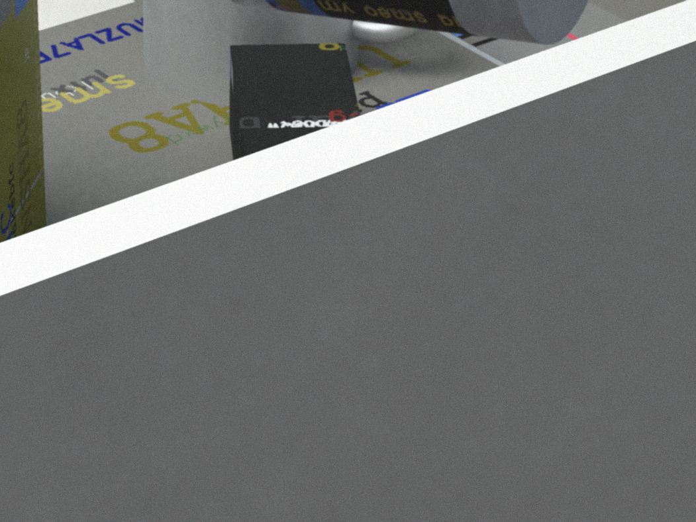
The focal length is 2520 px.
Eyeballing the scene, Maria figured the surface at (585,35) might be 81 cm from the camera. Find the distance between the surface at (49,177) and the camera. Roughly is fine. approx. 95 cm
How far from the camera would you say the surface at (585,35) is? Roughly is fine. approx. 107 cm
